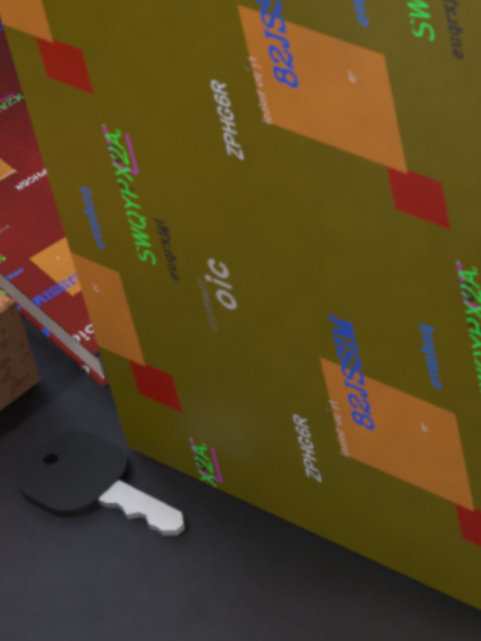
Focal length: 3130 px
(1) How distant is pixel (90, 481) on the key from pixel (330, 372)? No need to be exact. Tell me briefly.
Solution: Around 4 inches, point to point.
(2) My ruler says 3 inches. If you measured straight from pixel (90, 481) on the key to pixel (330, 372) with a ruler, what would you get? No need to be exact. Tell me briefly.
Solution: Straight line: 3 inches.
